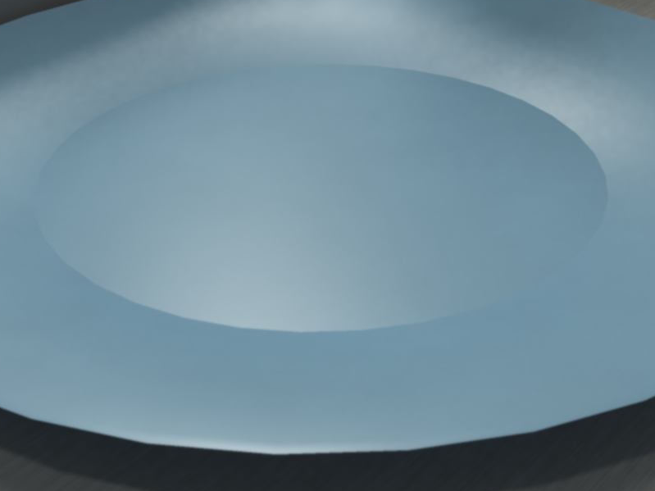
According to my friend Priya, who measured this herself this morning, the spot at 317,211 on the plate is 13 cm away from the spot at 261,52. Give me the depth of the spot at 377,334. 33 cm.
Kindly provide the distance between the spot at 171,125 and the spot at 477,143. 11 cm.
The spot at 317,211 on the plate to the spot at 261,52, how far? 13 cm.
